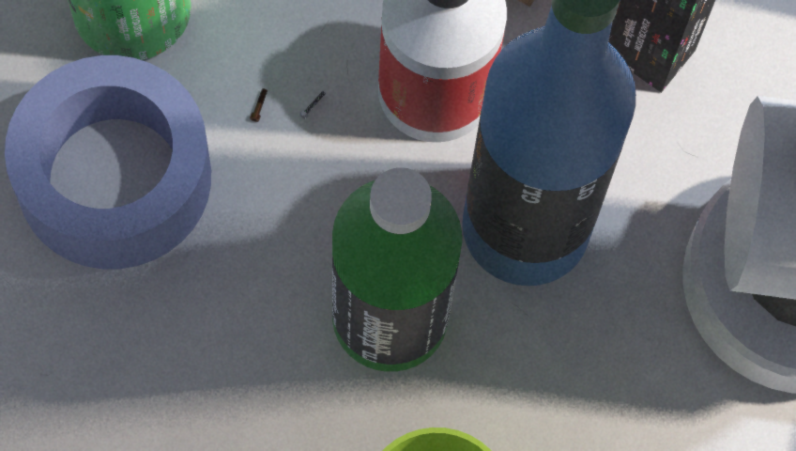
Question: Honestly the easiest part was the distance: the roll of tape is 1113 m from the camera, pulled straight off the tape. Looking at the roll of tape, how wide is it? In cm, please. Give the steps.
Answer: 1113 m can't be right, so I'll go by the picture.
Depth ~ 111.3 cm
Opposite edges: (15, 193), (205, 130)
Apparent size = sqrt((205 - 15)**2 + (193 - 130)**2) = 200 px
Focal length ~ 1960 px
True size = depth * apparent size / focal length = 111.3 * 200 / 1960 = 11.4 cm
